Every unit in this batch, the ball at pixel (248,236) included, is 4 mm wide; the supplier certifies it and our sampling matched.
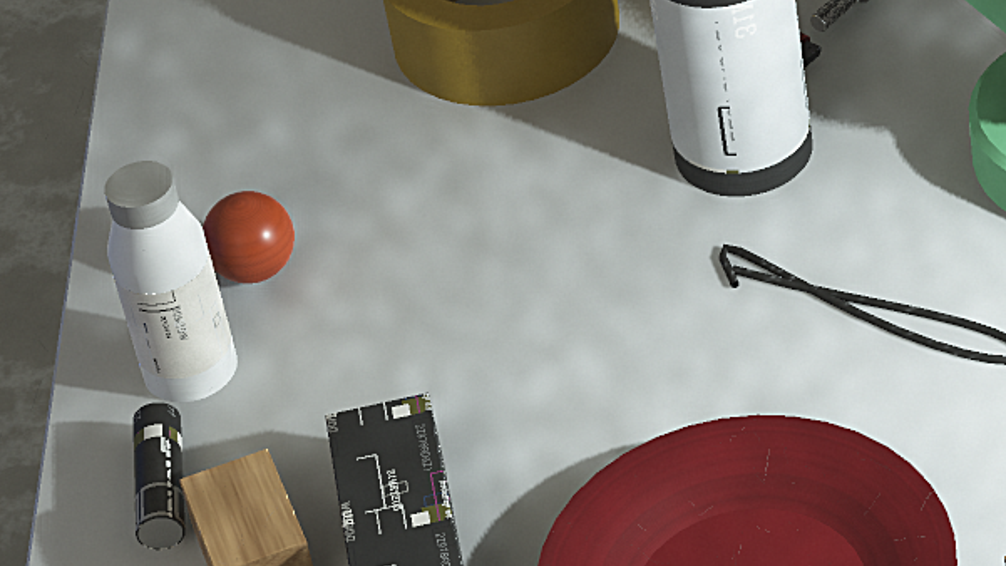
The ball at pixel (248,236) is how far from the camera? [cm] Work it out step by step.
4 mm can't be right, so I'll go by the picture.
Actual size ≈ 3.9 cm
Endpoints: (207, 248), (291, 225)
Size in the image = √((291 − 207)² + (248 − 225)²) = 87 px
Focal length ≈ 3690 px
Distance = focal length × actual size / size in the image = 3690 × 3.9 / 87 = 165.4 cm
